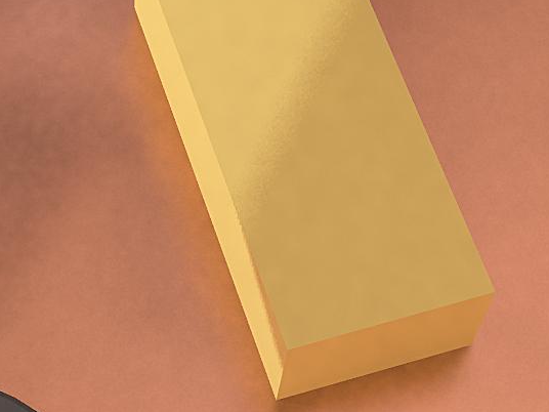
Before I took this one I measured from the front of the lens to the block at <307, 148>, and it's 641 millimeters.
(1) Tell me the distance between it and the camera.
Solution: 641 millimeters
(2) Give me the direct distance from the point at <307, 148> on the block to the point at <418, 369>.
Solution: 88 millimeters
